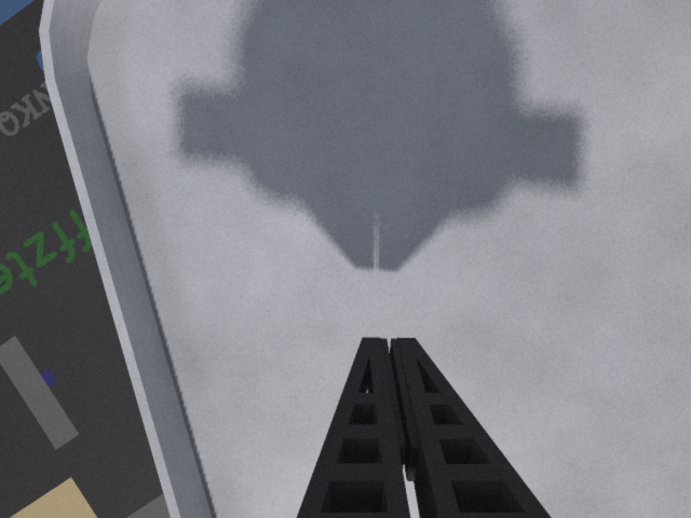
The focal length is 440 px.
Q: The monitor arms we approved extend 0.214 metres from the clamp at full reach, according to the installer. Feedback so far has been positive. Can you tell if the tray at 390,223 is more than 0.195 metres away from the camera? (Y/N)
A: N
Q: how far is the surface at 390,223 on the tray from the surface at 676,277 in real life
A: About 0.085 metres apart.
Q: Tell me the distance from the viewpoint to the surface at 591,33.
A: I'd say 0.128 metres.
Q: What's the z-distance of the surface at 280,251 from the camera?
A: Roughly 0.134 metres from the viewpoint.
